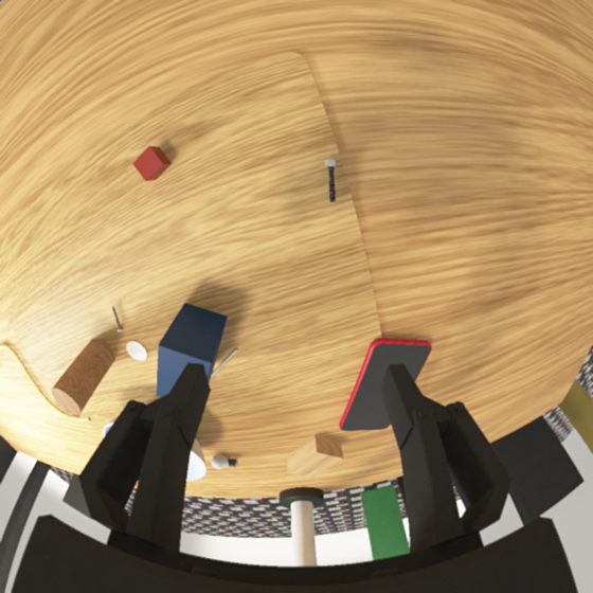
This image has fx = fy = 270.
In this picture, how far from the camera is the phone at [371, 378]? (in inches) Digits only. 10.3
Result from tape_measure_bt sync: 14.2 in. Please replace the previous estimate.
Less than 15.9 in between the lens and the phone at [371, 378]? Yep
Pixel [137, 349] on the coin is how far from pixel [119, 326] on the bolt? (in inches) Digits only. 1.8
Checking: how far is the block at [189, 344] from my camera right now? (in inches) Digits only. 9.8
